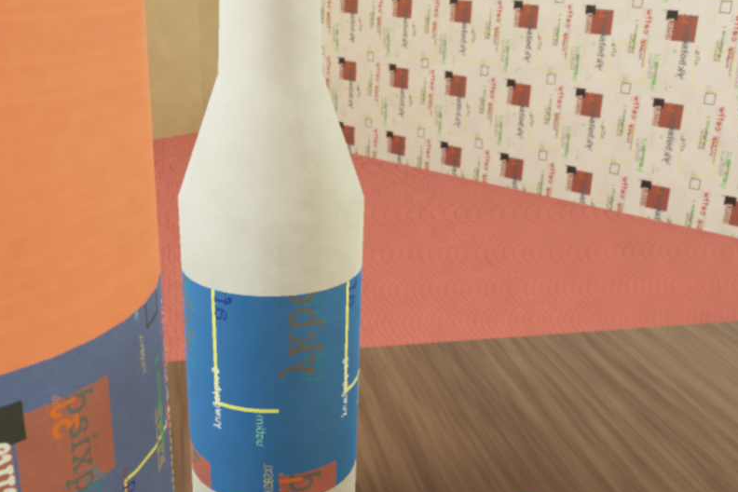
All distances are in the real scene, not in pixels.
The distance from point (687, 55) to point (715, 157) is 345mm.
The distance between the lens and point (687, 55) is 2745mm.
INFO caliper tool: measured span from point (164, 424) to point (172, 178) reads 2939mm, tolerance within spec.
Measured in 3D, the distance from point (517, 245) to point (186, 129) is 1867mm.
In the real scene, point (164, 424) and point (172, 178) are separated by 2939mm, point to point.
